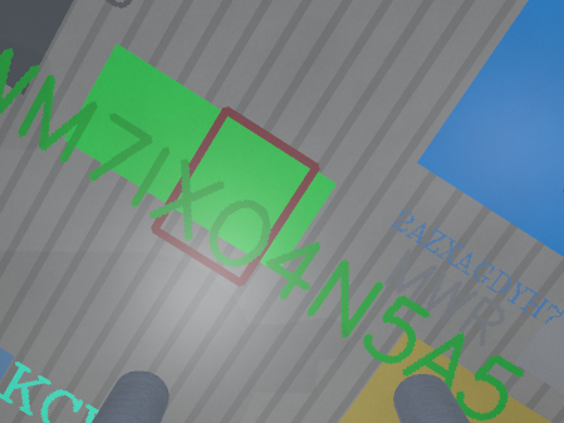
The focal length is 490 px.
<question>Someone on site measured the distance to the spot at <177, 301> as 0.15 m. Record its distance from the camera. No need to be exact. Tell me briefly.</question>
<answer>Based on your figure, 0.15 m.</answer>
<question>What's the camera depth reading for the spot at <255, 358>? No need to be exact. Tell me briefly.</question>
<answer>0.15 m.</answer>
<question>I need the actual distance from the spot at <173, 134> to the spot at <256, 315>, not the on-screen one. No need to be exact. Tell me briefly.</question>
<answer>Straight line: 0.06 m.</answer>
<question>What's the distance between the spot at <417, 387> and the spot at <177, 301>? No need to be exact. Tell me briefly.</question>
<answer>0.08 m</answer>
